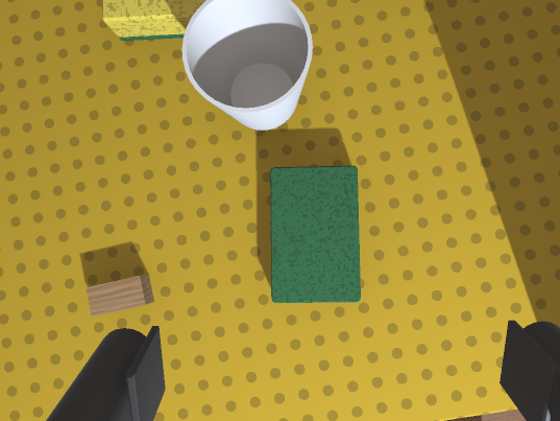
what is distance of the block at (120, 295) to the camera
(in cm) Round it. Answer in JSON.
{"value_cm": 37}
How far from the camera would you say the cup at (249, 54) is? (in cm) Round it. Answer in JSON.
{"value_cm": 38}
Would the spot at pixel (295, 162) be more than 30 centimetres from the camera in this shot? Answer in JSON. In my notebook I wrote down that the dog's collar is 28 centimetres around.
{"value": true}
